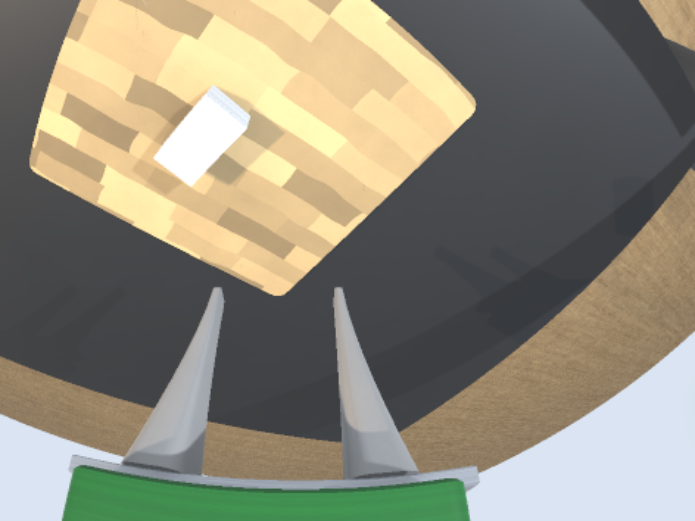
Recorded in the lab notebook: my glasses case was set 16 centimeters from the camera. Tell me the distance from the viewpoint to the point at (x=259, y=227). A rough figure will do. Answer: 29 centimeters
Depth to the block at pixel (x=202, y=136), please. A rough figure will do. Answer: 21 centimeters
